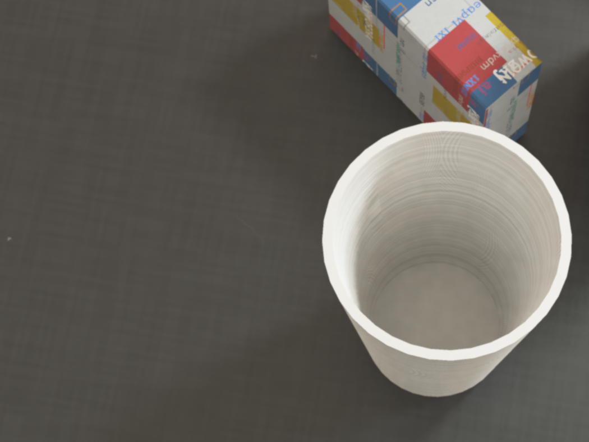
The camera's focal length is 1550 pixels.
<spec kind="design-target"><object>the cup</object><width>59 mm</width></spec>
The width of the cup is 75 mm.
